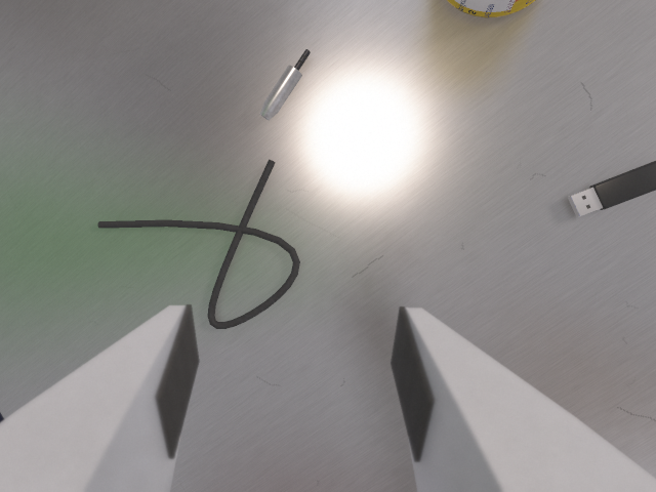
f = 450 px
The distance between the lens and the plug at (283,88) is 0.267 metres.
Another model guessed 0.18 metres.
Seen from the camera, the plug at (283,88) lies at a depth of 0.267 metres.
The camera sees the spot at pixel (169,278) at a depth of 0.283 metres.
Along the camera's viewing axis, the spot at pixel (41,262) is 0.294 metres out.
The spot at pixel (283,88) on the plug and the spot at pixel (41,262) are 0.202 metres apart.
